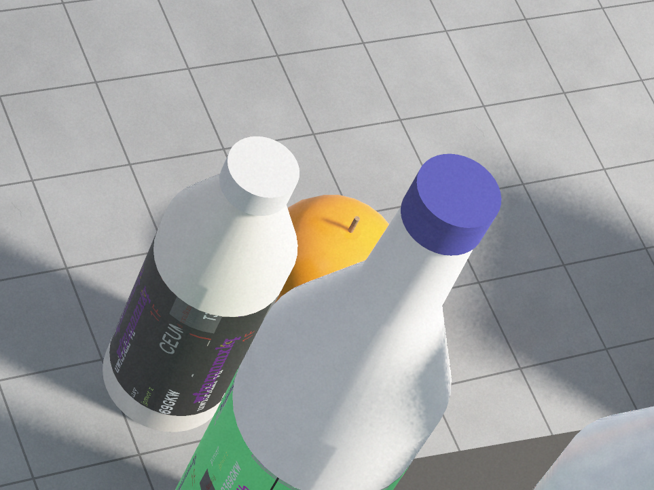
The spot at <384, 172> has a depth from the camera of 115 centimeters.
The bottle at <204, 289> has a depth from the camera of 94 centimeters.
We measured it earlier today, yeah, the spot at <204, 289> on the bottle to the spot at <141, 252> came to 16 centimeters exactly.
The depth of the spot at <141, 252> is 117 centimeters.
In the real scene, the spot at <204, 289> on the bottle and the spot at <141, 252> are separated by 16 centimeters, point to point.
